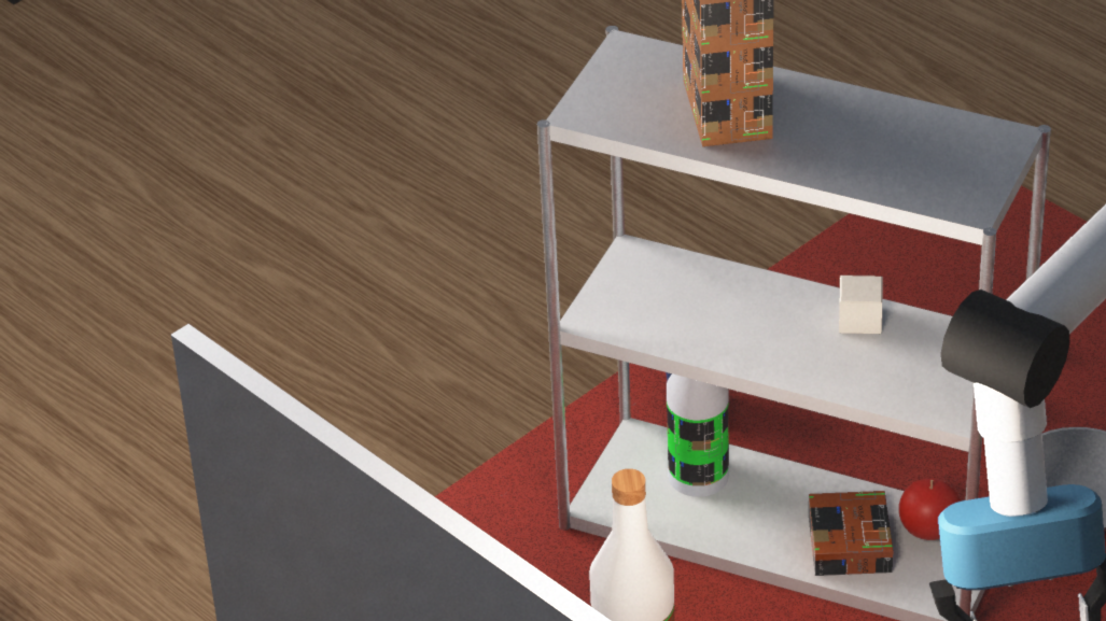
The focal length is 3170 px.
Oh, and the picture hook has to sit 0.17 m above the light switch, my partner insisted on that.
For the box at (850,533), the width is 0.08 m.
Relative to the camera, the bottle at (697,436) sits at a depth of 3.12 m.
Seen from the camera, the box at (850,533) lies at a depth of 3.09 m.
